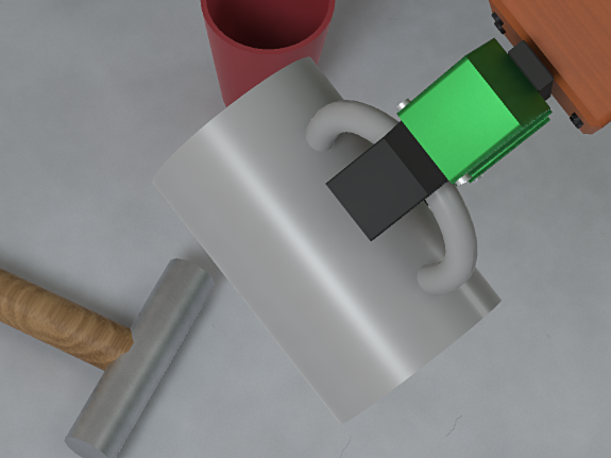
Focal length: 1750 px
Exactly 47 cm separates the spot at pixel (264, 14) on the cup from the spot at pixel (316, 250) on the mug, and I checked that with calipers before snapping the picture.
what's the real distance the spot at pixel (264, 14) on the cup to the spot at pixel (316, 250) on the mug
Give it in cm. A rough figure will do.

47 cm.

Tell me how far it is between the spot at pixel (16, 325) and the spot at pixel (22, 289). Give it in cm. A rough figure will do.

2 cm.

